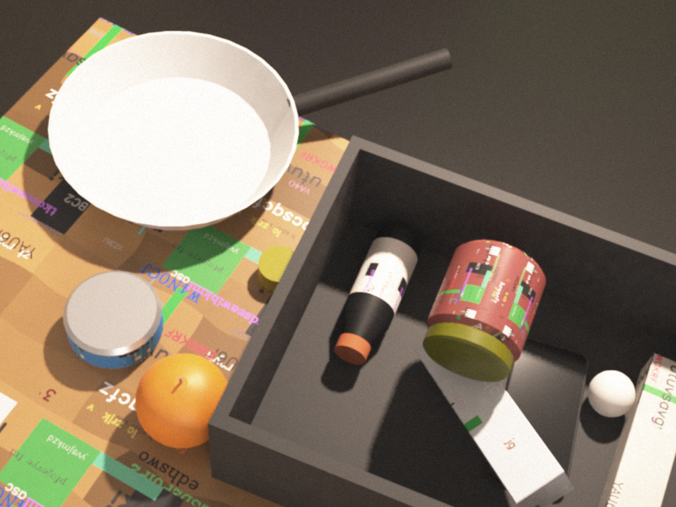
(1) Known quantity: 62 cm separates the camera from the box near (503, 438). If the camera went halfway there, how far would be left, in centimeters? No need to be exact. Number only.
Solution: 31
